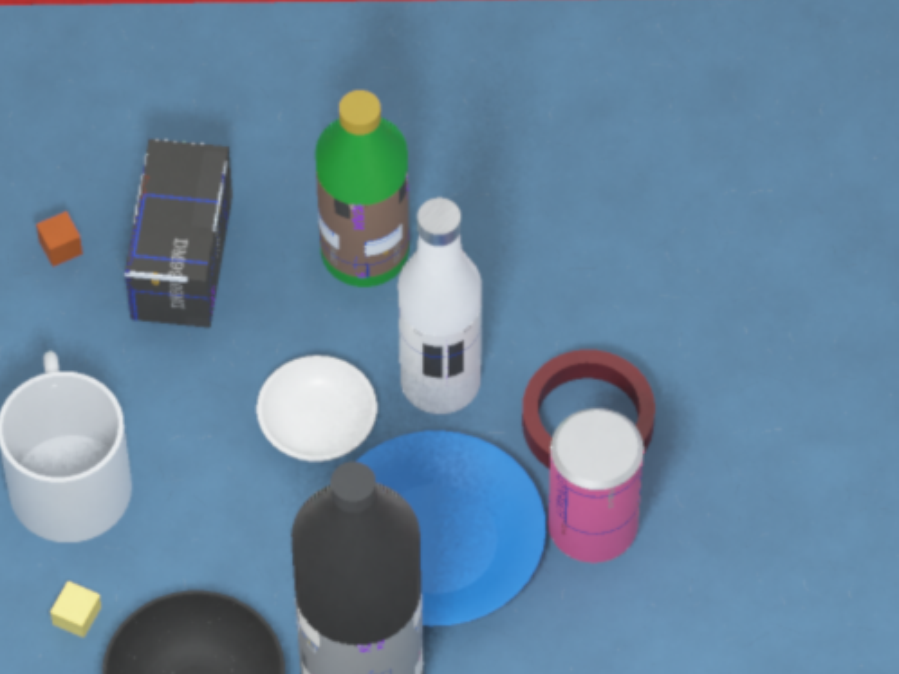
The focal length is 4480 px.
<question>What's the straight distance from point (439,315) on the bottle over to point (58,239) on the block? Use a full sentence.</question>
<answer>As the crow flies, point (439,315) on the bottle to point (58,239) on the block is 0.34 m.</answer>
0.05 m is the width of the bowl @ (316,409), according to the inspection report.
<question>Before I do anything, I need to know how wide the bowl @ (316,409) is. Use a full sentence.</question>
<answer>The width of the bowl @ (316,409) is 0.05 m.</answer>
